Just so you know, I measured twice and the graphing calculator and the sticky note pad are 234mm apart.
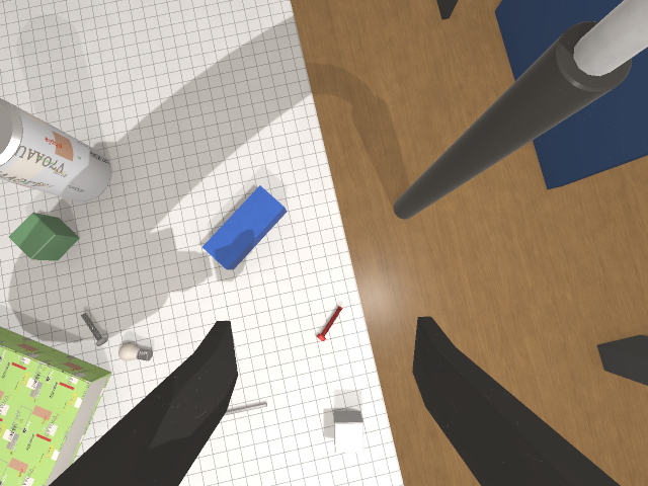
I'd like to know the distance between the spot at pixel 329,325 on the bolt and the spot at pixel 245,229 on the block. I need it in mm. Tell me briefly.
Around 143mm, point to point.
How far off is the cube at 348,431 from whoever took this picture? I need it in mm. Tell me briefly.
Looks like 333mm.
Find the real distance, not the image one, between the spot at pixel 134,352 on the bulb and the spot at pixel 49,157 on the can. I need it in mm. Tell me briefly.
It's about 212mm.
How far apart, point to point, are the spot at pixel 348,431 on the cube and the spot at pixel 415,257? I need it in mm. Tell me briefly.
That's roughly 1005mm.
